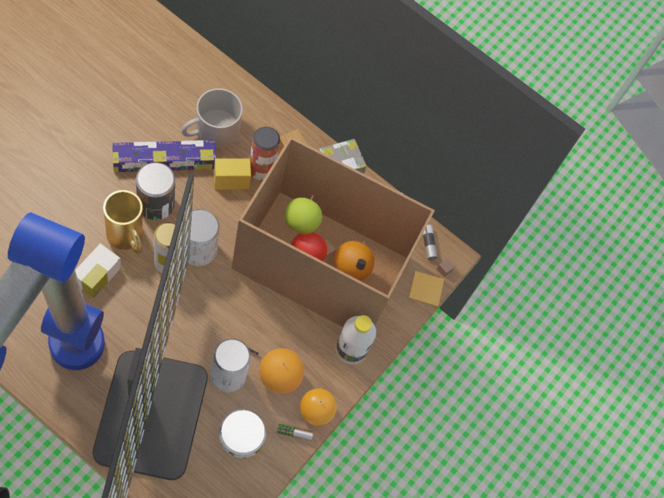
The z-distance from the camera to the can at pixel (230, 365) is 1.97 metres.
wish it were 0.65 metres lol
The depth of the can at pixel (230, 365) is 1.97 metres.
